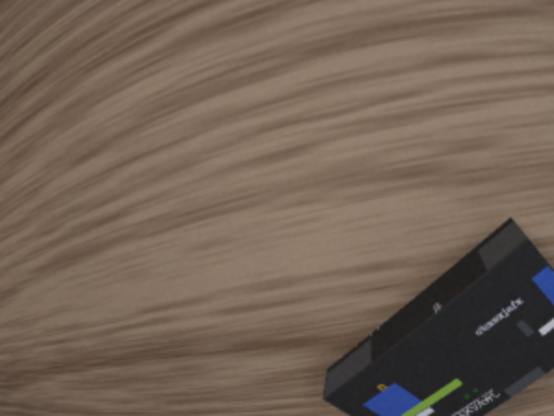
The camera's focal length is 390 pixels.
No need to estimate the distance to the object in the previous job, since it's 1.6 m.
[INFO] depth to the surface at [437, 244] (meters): 0.17
